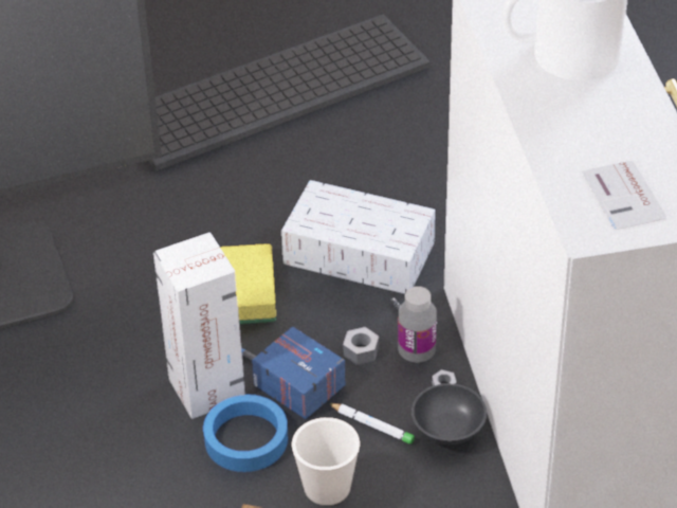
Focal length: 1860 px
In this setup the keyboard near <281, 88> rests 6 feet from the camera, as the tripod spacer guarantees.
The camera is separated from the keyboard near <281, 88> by 6 feet.
